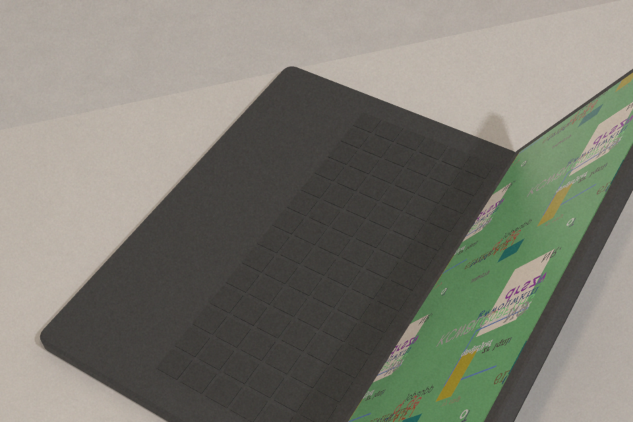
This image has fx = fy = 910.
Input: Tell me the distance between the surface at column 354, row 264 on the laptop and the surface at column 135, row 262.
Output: 151mm
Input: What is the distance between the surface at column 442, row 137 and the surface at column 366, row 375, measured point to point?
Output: 214mm
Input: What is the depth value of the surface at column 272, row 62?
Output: 1929mm
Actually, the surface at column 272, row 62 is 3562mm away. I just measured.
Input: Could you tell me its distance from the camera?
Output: 3562mm
